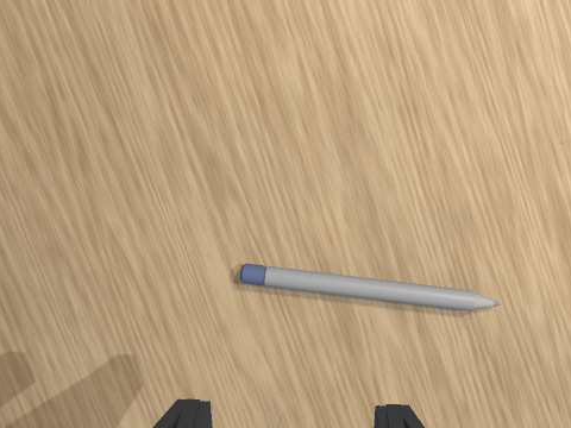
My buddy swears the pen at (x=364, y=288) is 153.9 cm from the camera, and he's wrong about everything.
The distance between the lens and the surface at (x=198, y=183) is 21.2 cm.
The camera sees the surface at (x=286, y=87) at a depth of 20.1 cm.
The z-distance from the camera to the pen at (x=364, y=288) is 20.2 cm.
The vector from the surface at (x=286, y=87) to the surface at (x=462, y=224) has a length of 8.2 cm.
